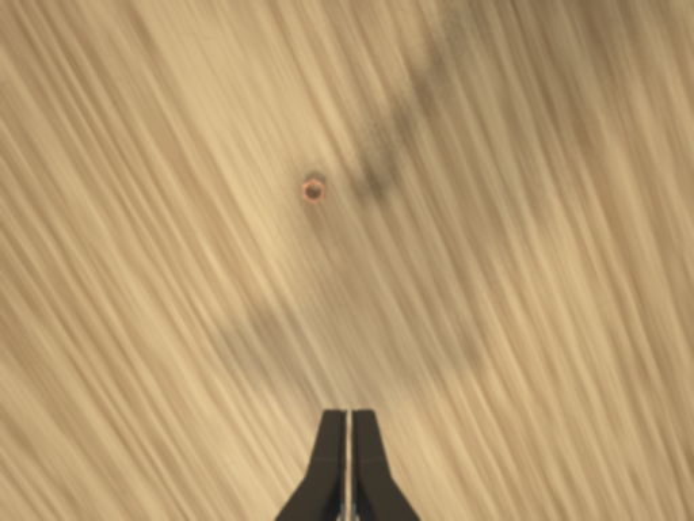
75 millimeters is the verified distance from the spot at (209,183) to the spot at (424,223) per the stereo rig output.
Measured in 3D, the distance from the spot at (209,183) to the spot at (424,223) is 75 millimeters.
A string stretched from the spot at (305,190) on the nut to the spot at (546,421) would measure 125 millimeters.
